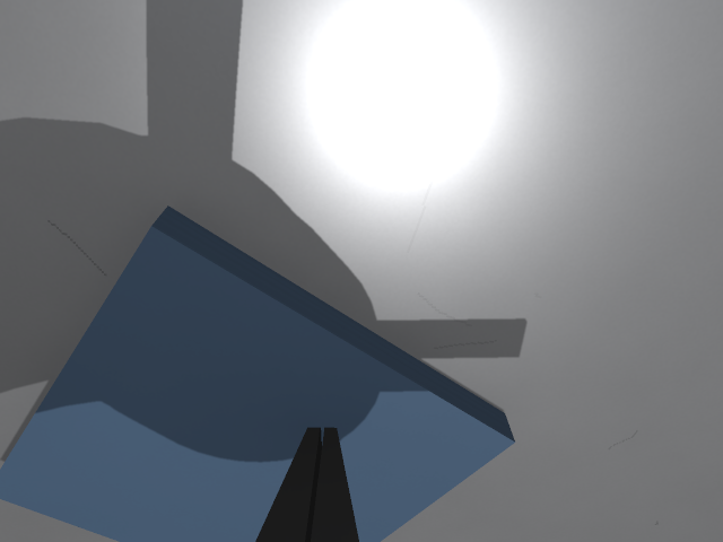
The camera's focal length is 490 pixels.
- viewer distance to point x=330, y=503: 3.6 inches
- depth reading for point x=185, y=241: 3.7 inches
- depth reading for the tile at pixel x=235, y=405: 4.5 inches
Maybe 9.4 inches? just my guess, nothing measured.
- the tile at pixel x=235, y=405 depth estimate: 4.5 inches
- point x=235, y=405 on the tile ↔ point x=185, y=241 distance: 1.7 inches
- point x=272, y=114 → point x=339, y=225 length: 1 inch
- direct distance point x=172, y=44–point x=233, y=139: 0.7 inches
